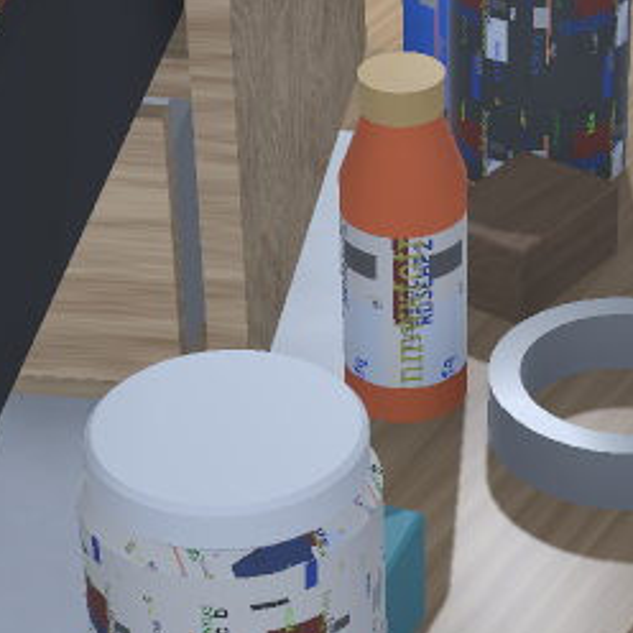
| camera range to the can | 102.8 cm |
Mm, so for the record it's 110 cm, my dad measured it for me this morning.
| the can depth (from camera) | 110 cm |
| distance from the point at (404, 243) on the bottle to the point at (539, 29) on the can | 17.1 cm |
